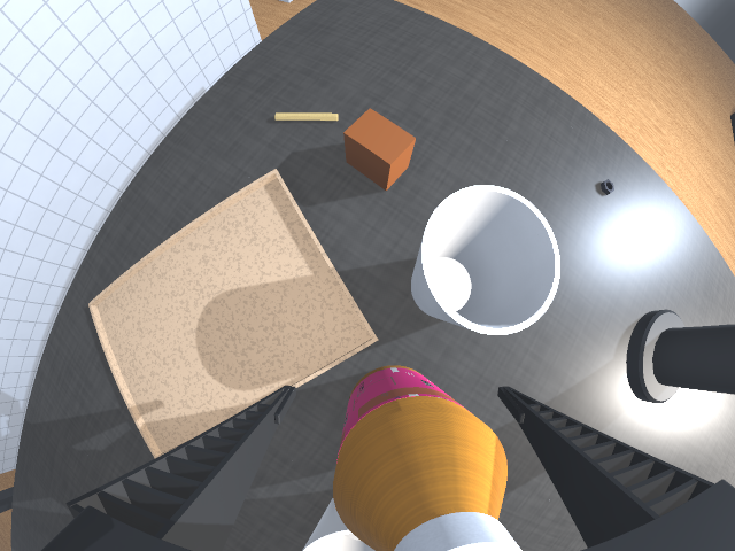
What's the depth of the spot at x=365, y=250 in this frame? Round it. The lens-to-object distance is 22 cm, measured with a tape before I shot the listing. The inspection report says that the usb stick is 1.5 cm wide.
22 cm
